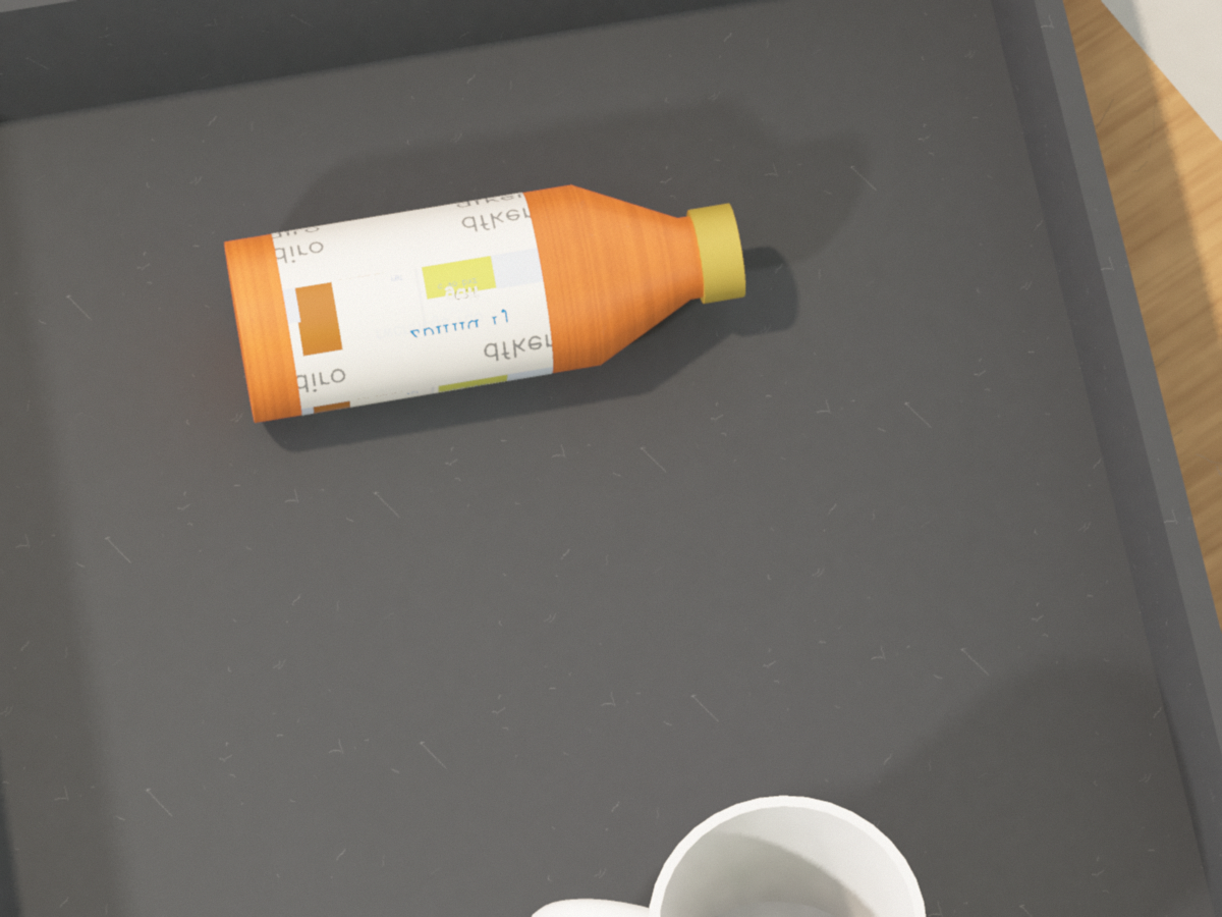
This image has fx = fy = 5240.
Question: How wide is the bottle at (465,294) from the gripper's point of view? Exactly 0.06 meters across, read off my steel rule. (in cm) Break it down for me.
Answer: Physical size ≈ 6.0 cm, as given
Answer: 6.0 cm
